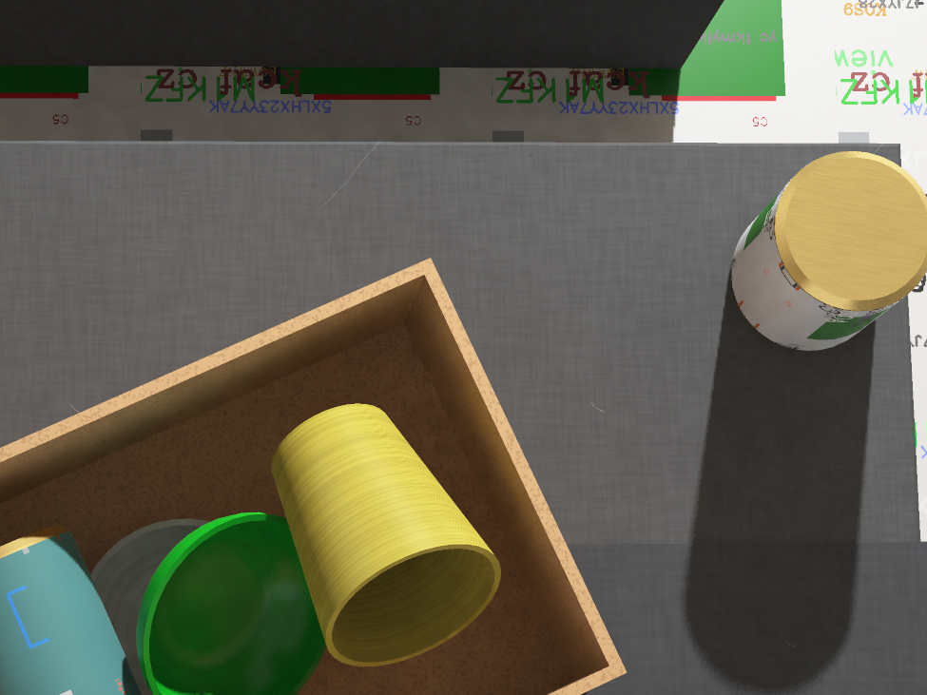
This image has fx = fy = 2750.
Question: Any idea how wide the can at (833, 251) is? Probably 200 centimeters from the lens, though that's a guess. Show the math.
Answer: Depth ≈ 124.0 cm
Opposite edges: (777, 196), (889, 308)
Span in the image = √((889 − 777)² + (308 − 196)²) = 158 px
True span = depth × span in the image ÷ focal length = 124.0 × 158 ÷ 2750 = 7.1 cm
